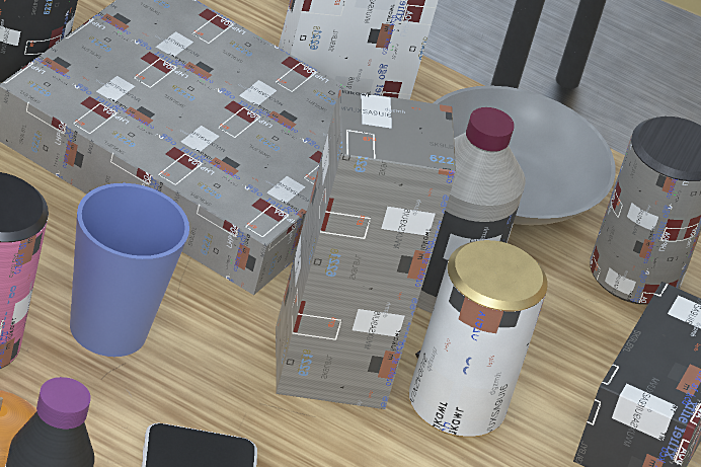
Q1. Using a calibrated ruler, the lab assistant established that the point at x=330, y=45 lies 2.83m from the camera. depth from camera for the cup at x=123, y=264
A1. That's 2.54m.

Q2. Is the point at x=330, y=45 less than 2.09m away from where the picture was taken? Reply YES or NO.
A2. NO

